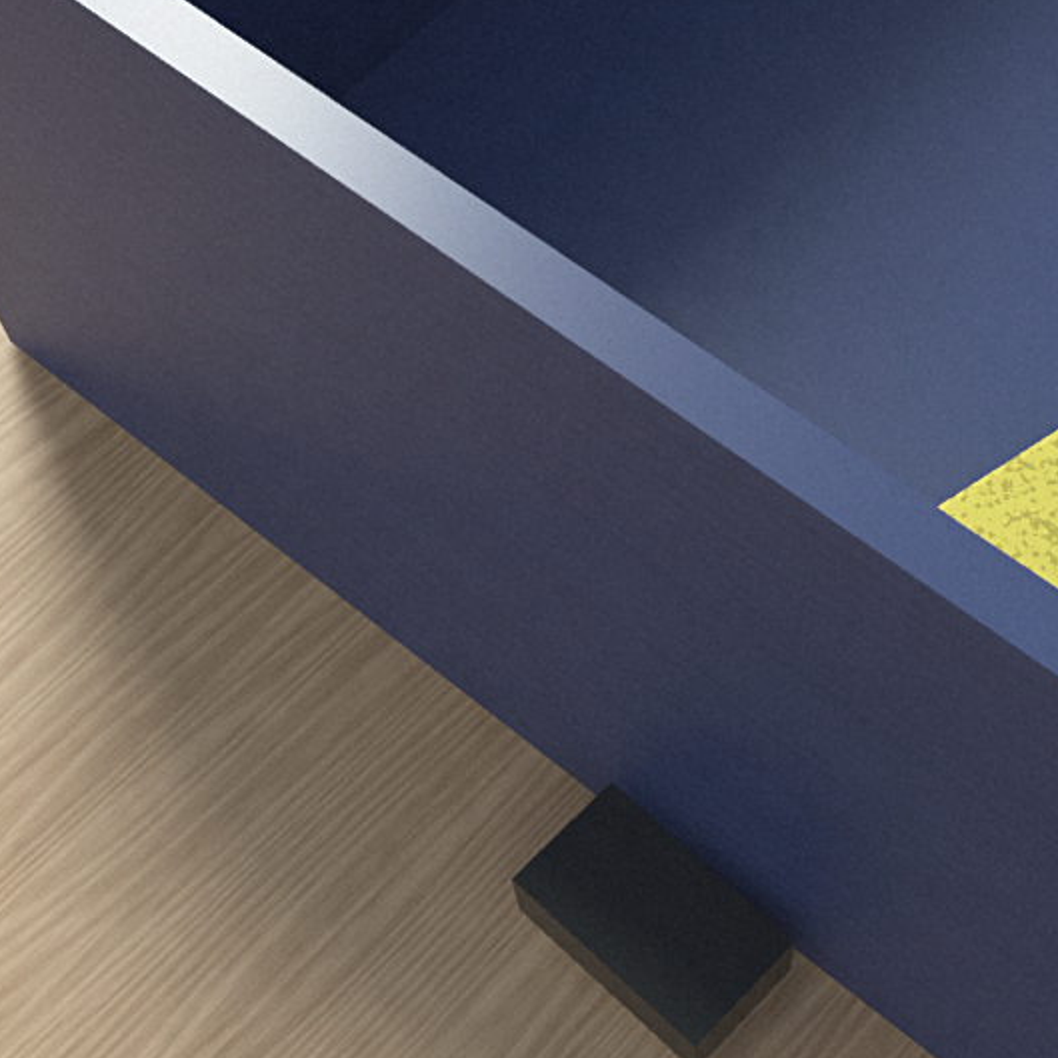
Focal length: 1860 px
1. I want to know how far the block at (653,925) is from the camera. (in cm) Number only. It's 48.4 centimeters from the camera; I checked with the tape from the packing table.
48.4
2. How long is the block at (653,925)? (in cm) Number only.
6.9
